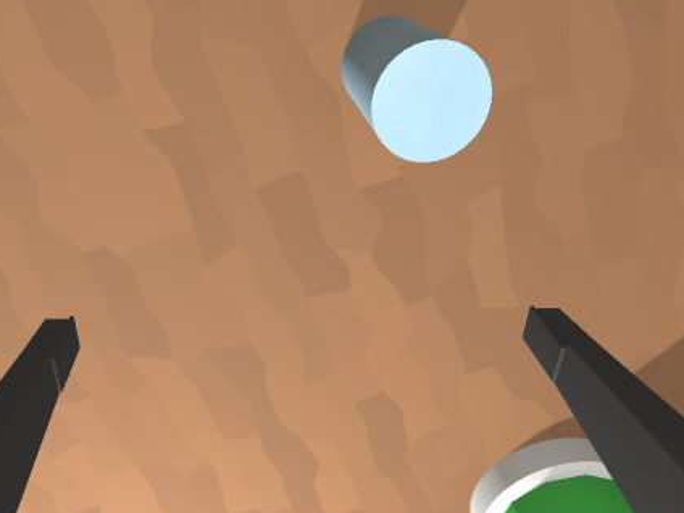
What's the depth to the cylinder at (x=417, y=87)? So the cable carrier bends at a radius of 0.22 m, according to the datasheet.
around 0.175 m

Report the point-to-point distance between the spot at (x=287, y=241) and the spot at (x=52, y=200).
around 0.099 m

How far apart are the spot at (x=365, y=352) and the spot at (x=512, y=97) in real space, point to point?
around 0.127 m

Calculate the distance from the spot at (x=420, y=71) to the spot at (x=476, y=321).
around 0.149 m

